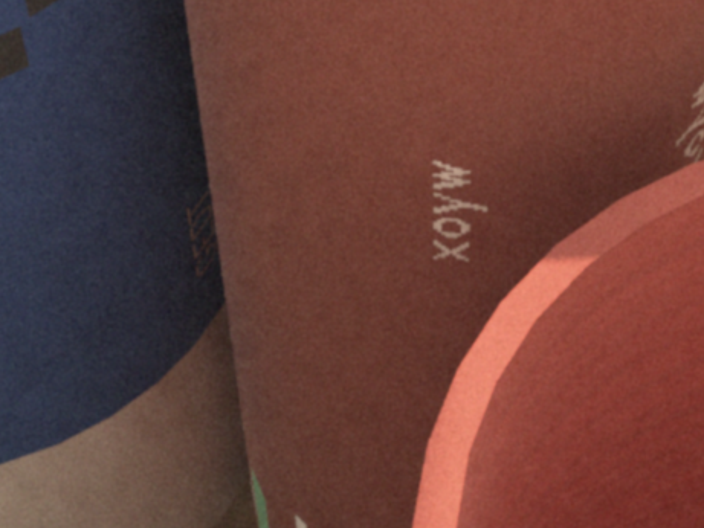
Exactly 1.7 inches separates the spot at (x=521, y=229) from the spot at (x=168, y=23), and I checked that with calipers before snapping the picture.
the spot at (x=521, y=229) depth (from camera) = 6.9 inches
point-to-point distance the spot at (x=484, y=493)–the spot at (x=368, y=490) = 2.3 inches
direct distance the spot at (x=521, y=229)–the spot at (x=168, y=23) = 1.7 inches
